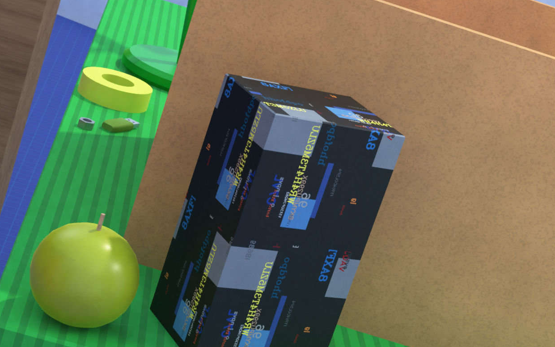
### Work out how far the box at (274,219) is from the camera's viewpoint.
78.4 centimeters

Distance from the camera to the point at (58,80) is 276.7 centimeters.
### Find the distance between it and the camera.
276.7 centimeters

